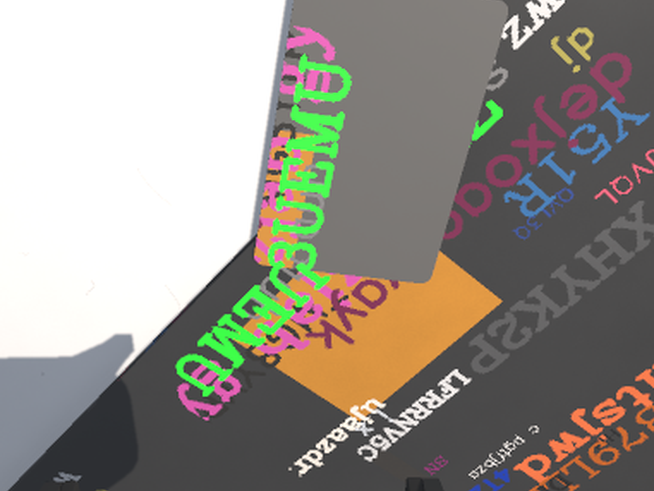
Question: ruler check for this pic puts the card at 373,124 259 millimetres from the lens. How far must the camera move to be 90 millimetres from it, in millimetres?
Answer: 169 millimetres

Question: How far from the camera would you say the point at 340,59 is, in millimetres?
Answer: 247 millimetres

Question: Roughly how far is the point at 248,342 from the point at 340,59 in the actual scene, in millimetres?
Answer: 115 millimetres

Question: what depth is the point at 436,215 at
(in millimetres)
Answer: 278 millimetres

